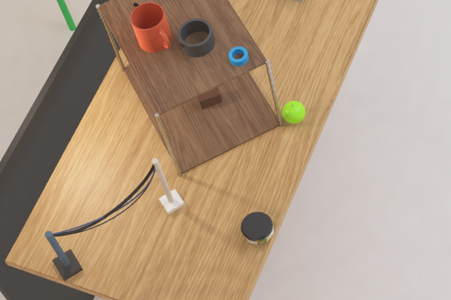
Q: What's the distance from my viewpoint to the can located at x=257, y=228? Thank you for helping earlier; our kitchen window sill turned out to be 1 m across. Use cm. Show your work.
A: Actual span ≈ 8.1 cm
Edge pixels: (242, 232), (272, 224)
Apparent span = √((272 − 242)² + (232 − 224)²) = 31 px
Focal length ≈ 1170 px
Depth = focal length × actual span ÷ apparent span = 1170 × 8.1 ÷ 31 = 305.7 cm
